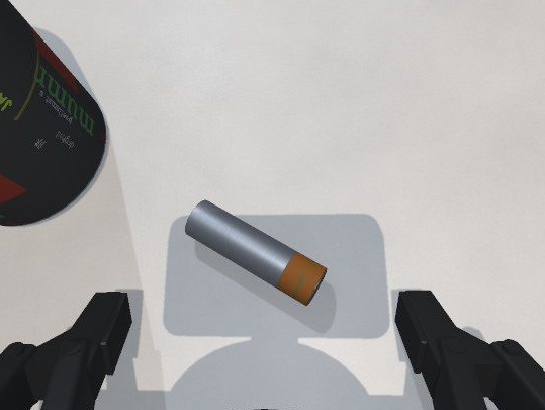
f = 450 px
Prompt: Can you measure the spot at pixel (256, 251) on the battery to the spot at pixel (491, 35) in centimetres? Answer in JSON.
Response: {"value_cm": 13.2}

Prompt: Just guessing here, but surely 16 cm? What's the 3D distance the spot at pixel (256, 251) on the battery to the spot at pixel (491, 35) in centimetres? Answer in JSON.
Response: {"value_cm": 13.2}

